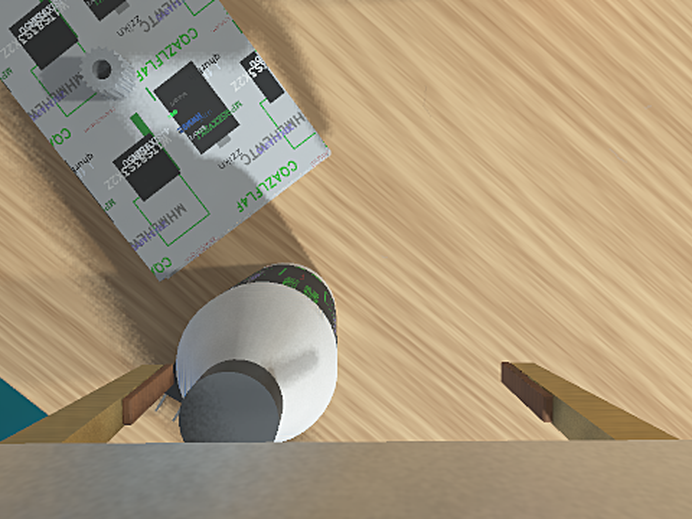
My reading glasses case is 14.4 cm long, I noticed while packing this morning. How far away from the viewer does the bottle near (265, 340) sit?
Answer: Maybe 16.7 cm.
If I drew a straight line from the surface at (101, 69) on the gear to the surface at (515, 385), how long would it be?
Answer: About 28 cm, straight-line.
